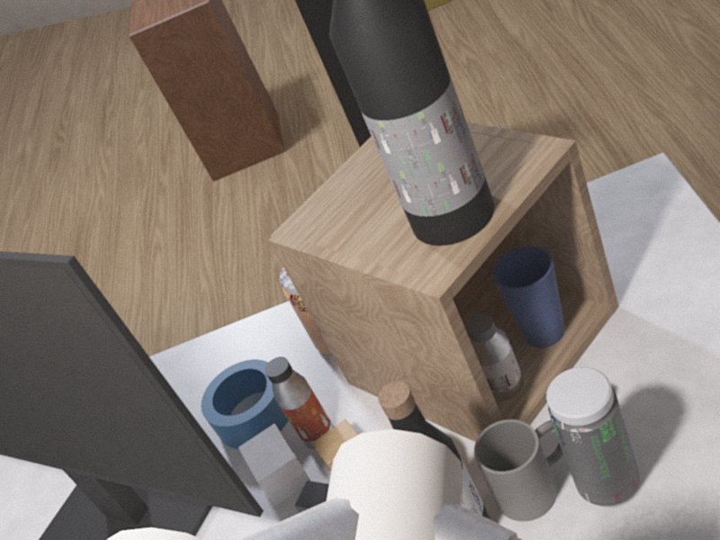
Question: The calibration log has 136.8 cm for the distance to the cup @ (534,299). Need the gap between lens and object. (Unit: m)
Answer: 1.368 m

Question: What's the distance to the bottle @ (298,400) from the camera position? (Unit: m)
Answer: Roughly 1.421 m

